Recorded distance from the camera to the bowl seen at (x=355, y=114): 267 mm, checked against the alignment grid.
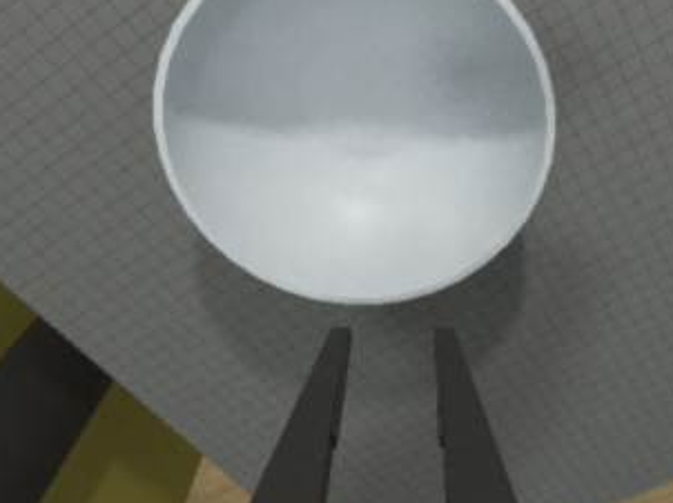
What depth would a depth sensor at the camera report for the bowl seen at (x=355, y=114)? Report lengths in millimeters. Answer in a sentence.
Measured from the camera, the bowl seen at (x=355, y=114) is 267 mm away.

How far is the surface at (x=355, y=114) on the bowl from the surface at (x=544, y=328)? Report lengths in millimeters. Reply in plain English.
Straight-line distance, the surface at (x=355, y=114) on the bowl to the surface at (x=544, y=328): 163 mm.

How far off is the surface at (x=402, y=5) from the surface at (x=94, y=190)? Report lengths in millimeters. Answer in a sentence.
From the surface at (x=94, y=190) to the surface at (x=402, y=5) it is 176 mm.

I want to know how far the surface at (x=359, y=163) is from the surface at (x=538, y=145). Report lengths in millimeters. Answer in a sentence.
A straight line from the surface at (x=359, y=163) to the surface at (x=538, y=145) would be 91 mm long.

